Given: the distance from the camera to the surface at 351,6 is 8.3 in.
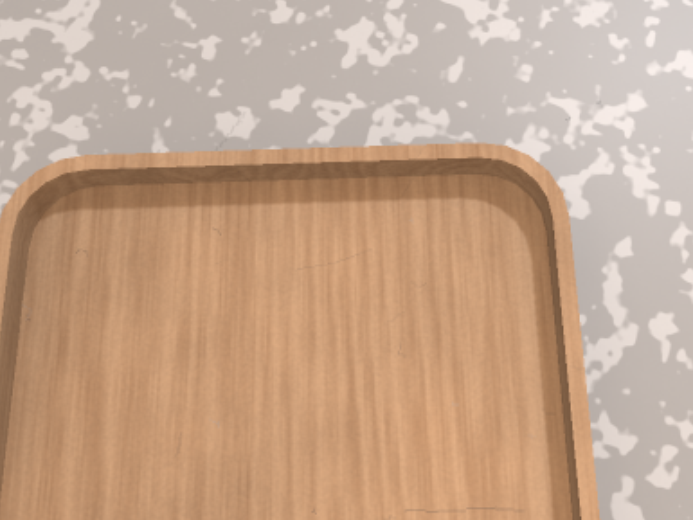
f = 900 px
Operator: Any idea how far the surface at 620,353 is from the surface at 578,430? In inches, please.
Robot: 0.9 in.
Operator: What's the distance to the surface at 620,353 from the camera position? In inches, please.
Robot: 7.1 in.
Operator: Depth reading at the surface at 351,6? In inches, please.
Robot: 8.3 in.
